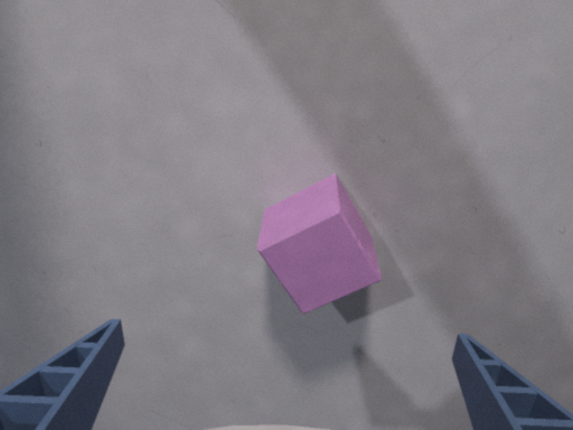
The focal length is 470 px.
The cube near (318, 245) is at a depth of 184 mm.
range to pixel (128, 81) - 195 mm
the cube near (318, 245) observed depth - 184 mm
